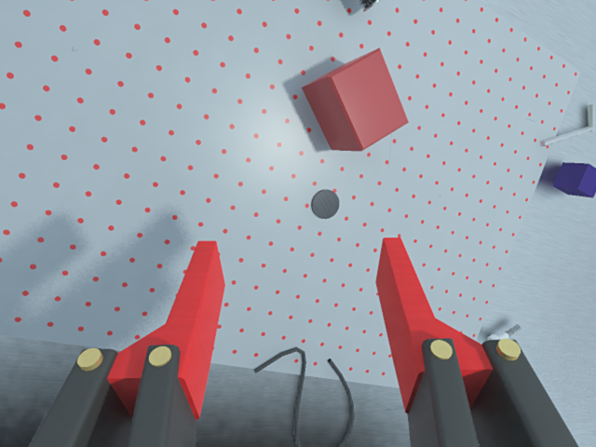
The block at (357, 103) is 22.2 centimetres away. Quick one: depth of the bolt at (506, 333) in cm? ~36cm
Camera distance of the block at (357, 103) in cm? 22.2cm
